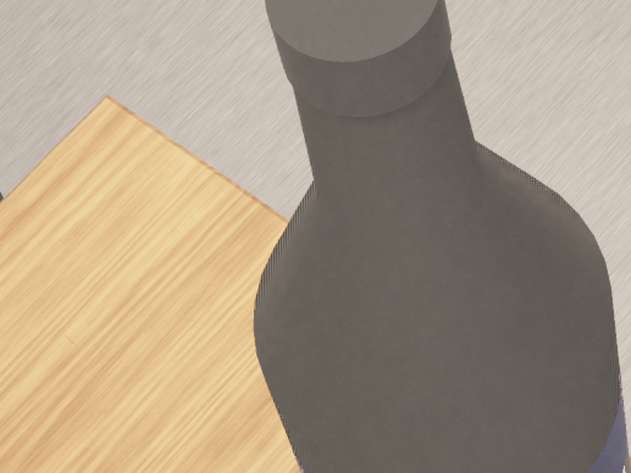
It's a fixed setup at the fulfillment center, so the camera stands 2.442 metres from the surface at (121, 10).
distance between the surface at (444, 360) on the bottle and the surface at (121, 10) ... 1.908 metres
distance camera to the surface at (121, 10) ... 2.442 metres
